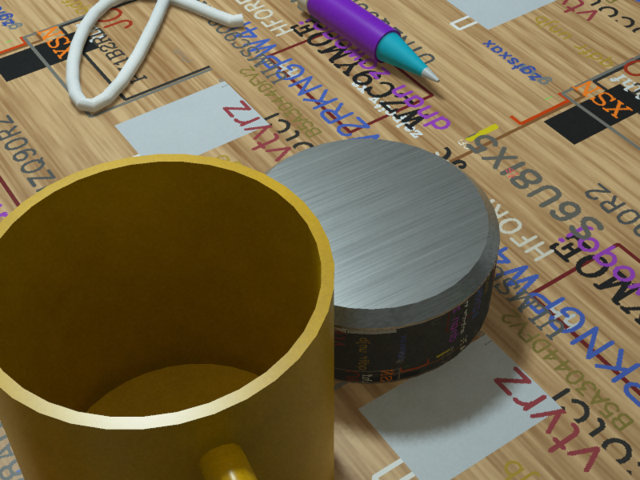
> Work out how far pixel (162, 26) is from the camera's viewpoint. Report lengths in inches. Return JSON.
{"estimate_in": 18.1}
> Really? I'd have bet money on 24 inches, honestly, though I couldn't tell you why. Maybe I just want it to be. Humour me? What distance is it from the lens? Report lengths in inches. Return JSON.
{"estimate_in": 18.1}
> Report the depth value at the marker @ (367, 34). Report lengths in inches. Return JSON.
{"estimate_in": 17}
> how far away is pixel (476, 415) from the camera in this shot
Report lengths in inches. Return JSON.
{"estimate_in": 12.3}
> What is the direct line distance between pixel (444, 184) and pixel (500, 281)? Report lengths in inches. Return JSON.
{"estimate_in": 1.7}
